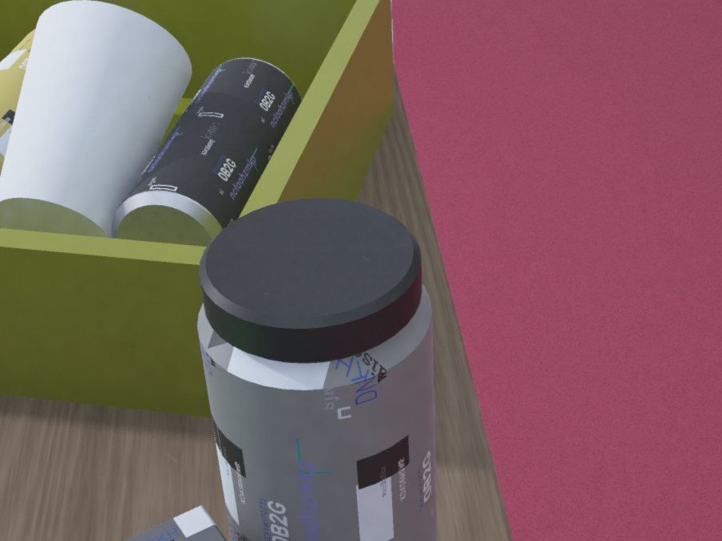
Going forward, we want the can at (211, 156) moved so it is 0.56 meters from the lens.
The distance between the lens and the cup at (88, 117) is 0.557 meters.
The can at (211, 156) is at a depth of 0.569 meters.
